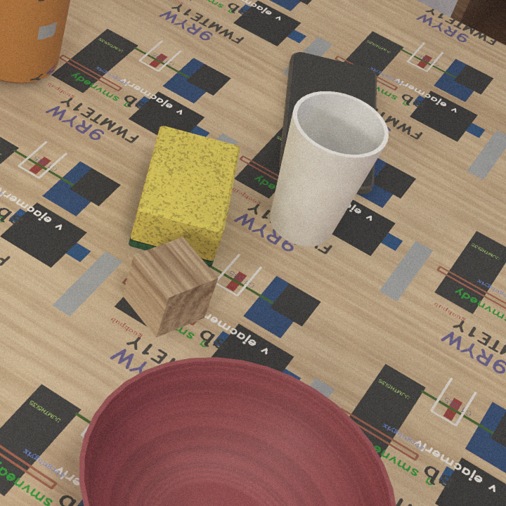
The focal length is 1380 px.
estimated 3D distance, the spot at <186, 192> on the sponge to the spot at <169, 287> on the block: 96 millimetres
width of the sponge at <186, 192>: 61 millimetres
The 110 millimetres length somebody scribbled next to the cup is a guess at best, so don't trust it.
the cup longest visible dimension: 113 millimetres
